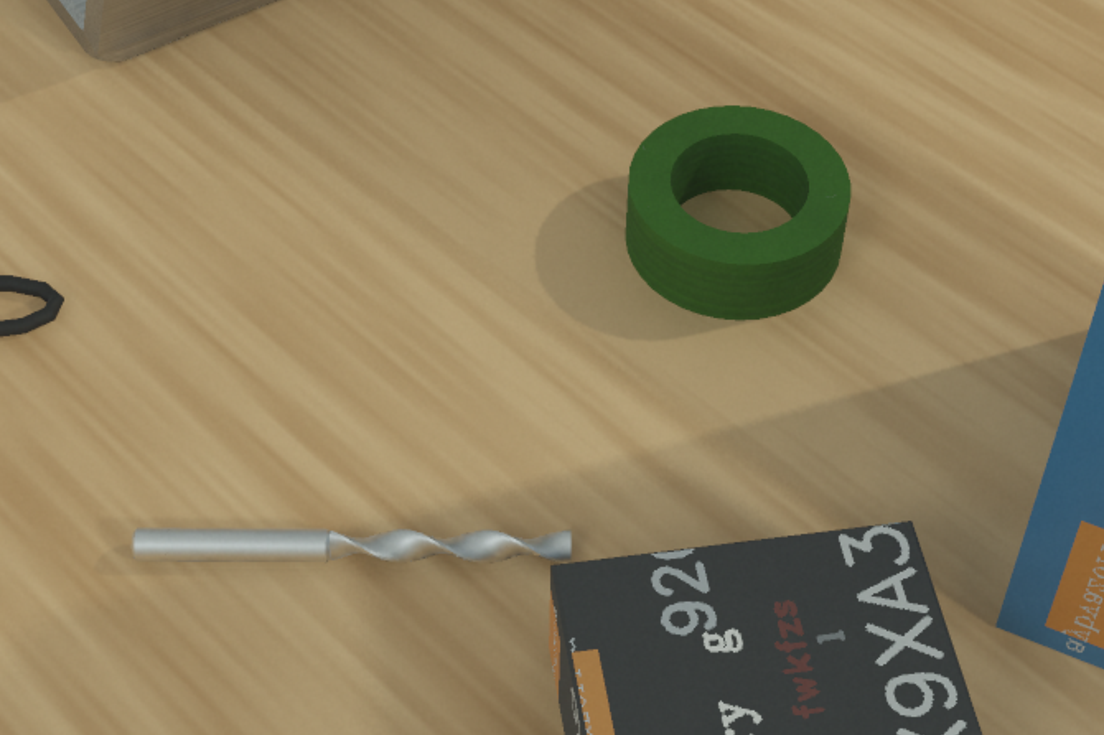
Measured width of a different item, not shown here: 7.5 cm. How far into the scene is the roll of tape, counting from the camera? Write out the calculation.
Real span ≈ 5.0 cm
Endpoints: (626, 206), (845, 219)
Apparent span = √((845 − 626)² + (219 − 206)²) = 219 px
Focal length ≈ 2070 px
Depth = focal length × real span / apparent span = 2070 × 5.0 / 219 = 47.3 cm
